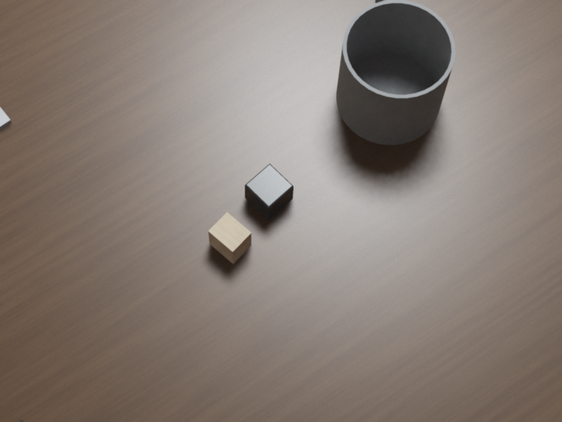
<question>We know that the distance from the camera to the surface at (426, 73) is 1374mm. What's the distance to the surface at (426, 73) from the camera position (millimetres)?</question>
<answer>1374mm.</answer>
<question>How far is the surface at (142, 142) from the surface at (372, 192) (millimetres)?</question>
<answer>256mm.</answer>
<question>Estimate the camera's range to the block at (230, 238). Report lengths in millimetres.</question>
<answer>1260mm.</answer>
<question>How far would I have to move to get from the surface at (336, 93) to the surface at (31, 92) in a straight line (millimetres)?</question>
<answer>339mm.</answer>
